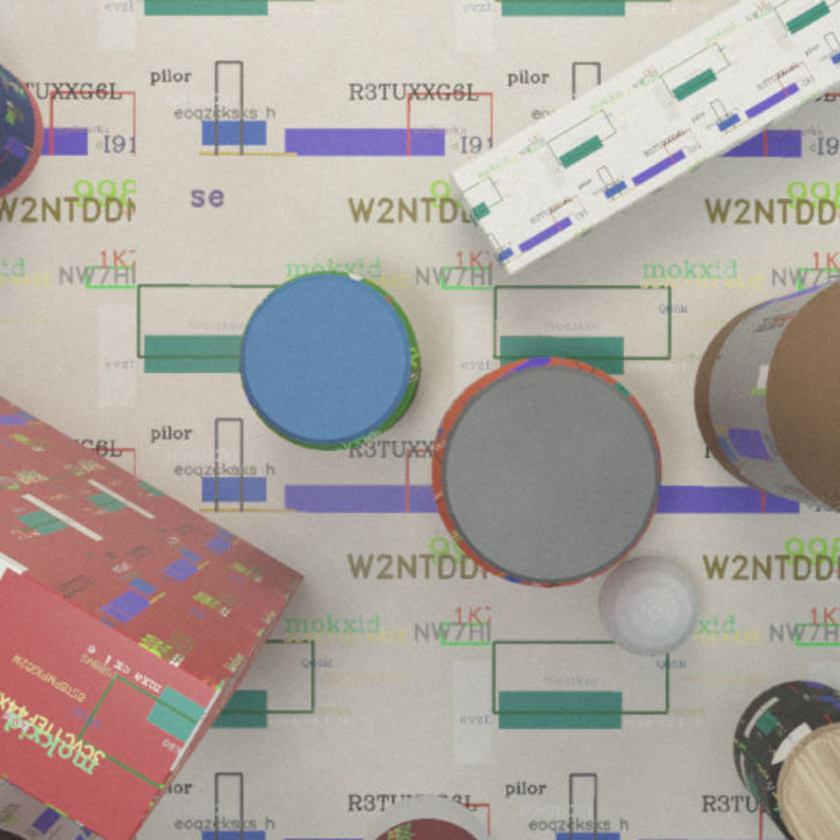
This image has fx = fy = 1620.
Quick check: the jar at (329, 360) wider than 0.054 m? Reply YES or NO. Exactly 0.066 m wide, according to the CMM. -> YES
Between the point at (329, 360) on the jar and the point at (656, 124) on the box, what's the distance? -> 0.191 m
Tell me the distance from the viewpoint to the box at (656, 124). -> 0.672 m
